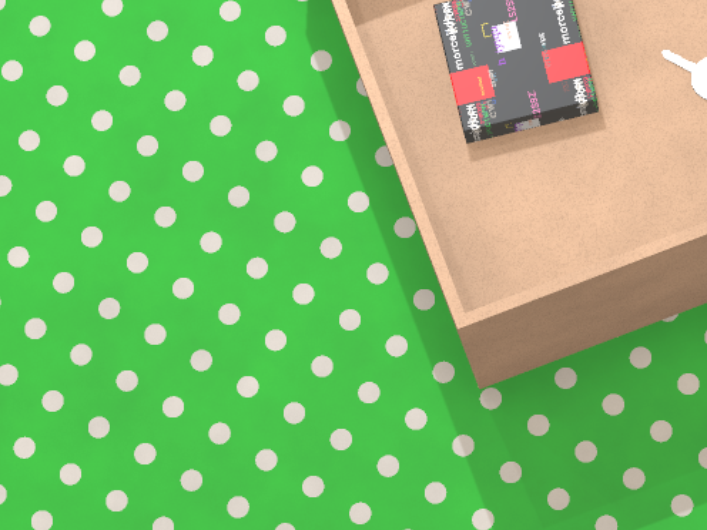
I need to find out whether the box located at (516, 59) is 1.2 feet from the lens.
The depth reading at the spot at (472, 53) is 7.3 feet.
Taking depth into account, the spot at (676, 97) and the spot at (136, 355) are 1.2 feet apart.
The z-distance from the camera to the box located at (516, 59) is 7.3 feet.
